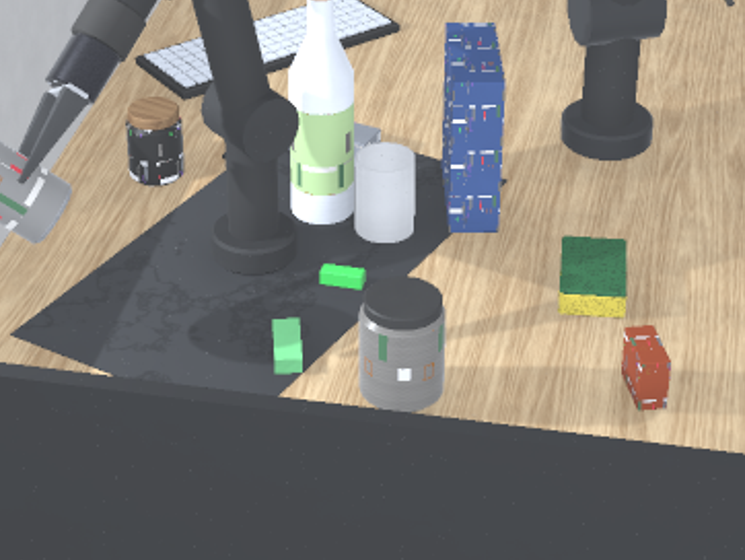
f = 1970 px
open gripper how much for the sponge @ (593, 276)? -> 0.07 m wide.
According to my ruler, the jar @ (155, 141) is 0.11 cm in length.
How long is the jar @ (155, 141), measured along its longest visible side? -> It looks closer to 0.11 m, so I'd double-check that 0.11 cm.
